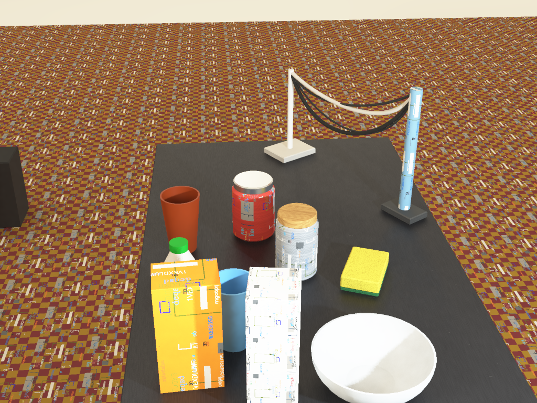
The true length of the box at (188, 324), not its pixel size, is 19.1 cm.
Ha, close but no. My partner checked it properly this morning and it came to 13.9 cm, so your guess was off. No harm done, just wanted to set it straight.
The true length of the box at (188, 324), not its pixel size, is 13.9 cm.
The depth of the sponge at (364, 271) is 90.8 cm.
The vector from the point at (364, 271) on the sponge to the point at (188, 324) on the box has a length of 28.5 cm.
